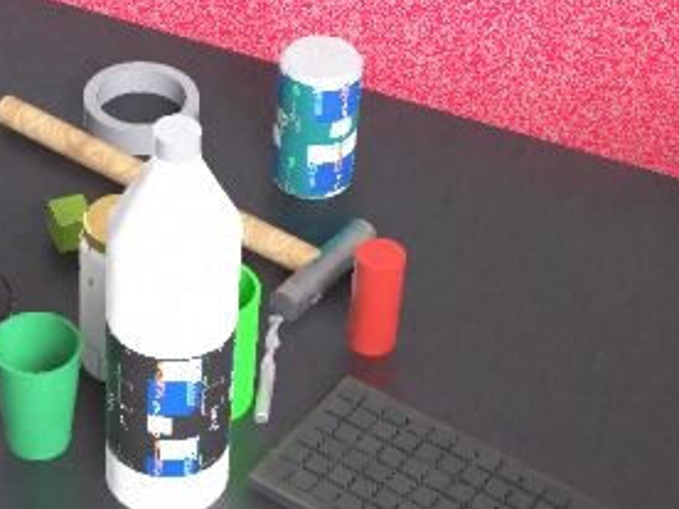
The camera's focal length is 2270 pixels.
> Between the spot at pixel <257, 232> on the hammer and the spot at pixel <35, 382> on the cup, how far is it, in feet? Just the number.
1
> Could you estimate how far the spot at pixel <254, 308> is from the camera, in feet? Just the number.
5.3
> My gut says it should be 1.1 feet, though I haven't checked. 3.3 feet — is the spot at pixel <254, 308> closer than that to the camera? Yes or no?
No.
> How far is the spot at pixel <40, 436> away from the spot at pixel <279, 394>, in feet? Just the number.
0.6
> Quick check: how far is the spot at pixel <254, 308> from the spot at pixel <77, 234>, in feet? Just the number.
0.8
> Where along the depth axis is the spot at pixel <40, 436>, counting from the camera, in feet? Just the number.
5.2
